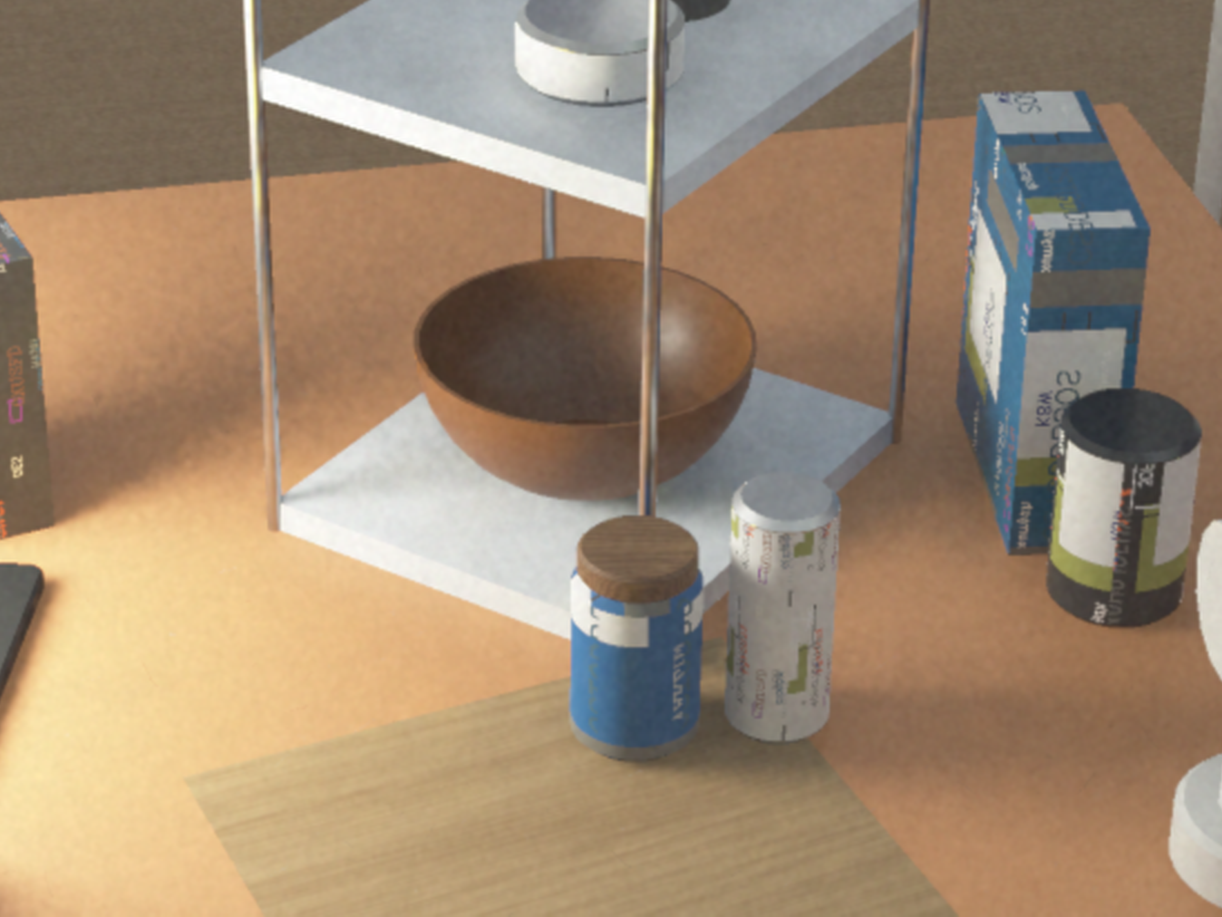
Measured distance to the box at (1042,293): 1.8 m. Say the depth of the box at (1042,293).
1.8 m
